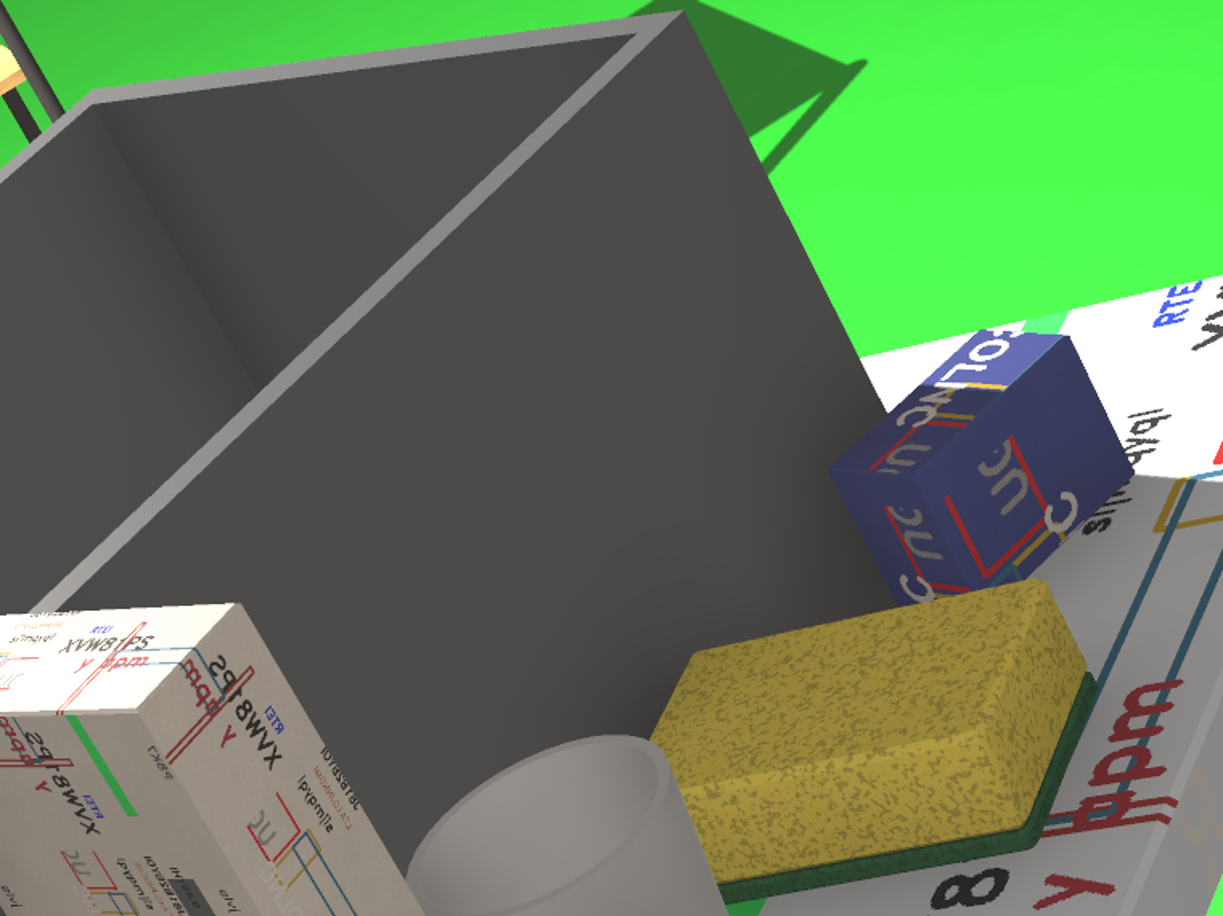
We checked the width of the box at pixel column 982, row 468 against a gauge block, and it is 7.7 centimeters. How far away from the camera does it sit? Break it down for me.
Physical size ≈ 7.7 cm, as given
Edge pixels: (878, 567), (1087, 376)
Size in the image = √((1087 − 878)² + (567 − 376)²) = 283 px
Focal length ≈ 4360 px
Depth = focal length × physical size ÷ size in the image = 4360 × 7.7 ÷ 283 = 118.6 cm
